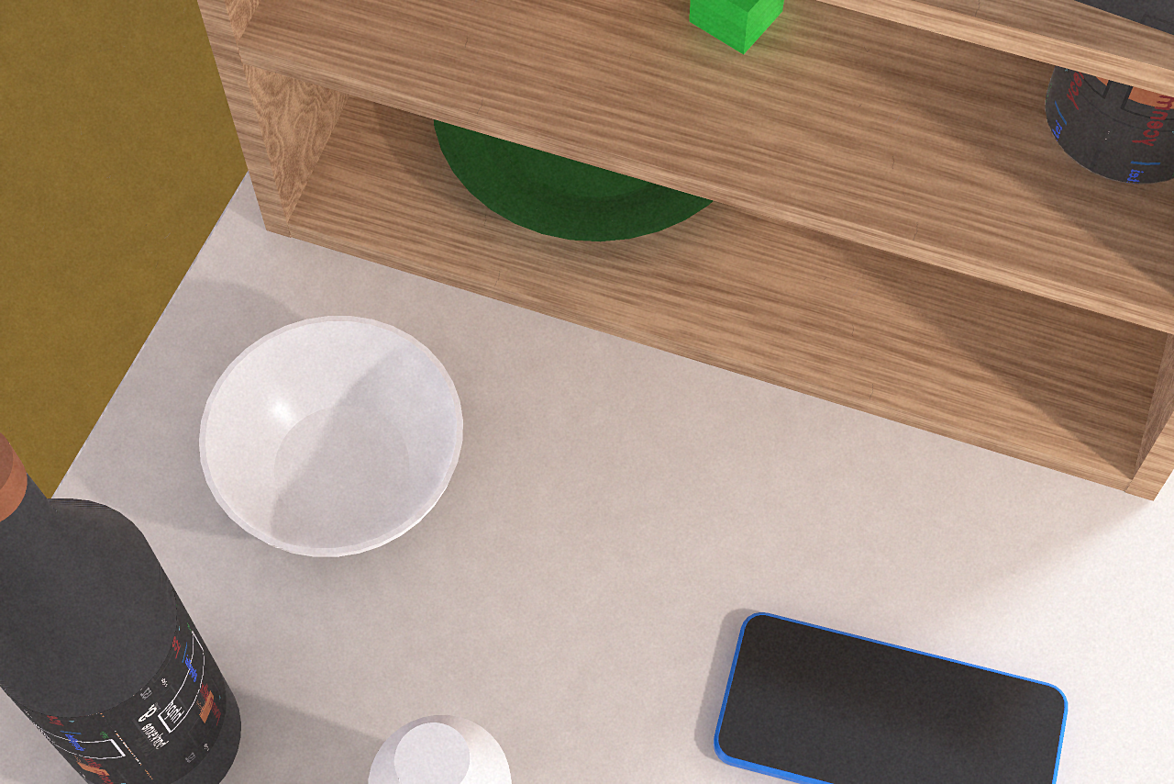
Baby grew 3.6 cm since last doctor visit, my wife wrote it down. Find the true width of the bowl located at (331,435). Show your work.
Depth: about 92.0 cm
Edge pixels: (219, 379), (443, 491)
Size in pixels = sqrt((443 - 219)^2 + (491 - 379)^2) = 250 px
Focal length: about 1930 px
Actual size = depth * size in pixels / focal length = 92.0 * 250 / 1930 = 11.9 cm
